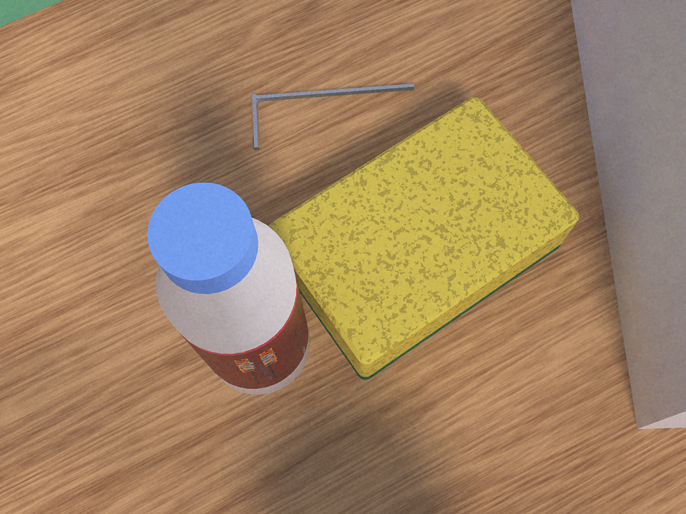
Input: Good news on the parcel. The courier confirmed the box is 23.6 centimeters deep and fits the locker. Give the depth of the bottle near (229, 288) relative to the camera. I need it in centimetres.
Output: 22.8
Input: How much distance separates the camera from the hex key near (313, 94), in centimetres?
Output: 39.2
